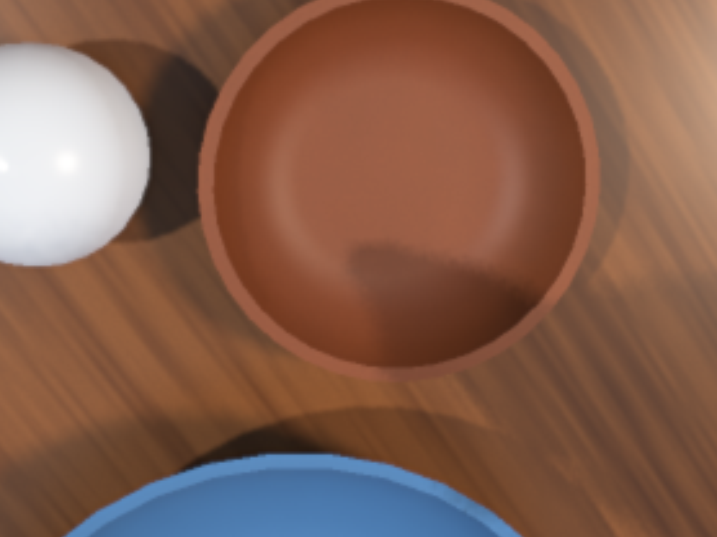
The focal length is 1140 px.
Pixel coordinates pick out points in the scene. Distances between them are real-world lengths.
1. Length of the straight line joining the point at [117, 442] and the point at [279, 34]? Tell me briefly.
Around 10 centimeters.
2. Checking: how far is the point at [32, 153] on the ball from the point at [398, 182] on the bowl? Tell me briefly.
Close to 8 centimeters.
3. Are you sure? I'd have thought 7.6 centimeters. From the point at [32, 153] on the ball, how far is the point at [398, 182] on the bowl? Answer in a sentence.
It comes to 8 centimeters.
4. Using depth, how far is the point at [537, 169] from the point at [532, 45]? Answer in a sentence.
My estimate is 2.9 centimeters.
